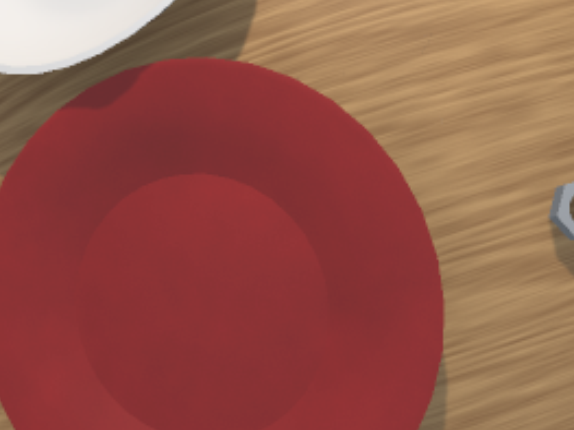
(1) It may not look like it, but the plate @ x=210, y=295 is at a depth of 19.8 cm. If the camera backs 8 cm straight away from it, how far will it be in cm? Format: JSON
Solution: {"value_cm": 27.8}
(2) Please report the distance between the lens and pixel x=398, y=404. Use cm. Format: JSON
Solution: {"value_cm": 17.2}
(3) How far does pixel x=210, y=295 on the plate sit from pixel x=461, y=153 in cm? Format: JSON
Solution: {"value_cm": 10.1}
